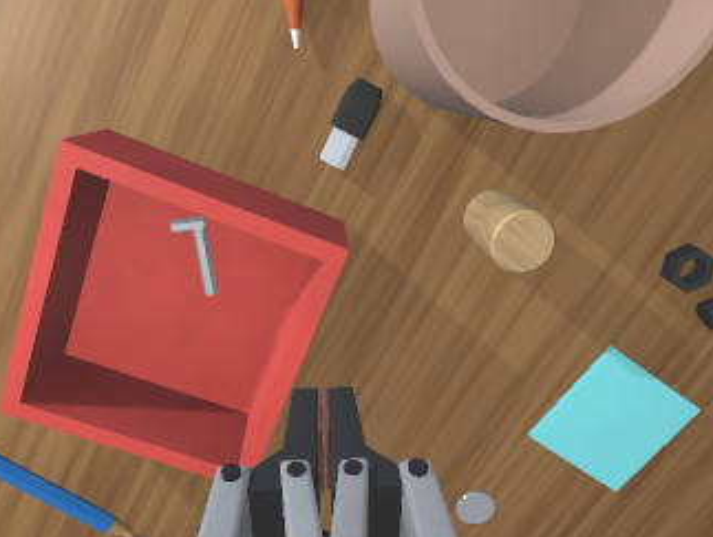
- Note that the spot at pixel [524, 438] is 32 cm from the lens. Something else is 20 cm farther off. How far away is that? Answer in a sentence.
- That comes to 52 cm.
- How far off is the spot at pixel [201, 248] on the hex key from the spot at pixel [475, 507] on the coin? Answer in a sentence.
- I get 20.8 cm.
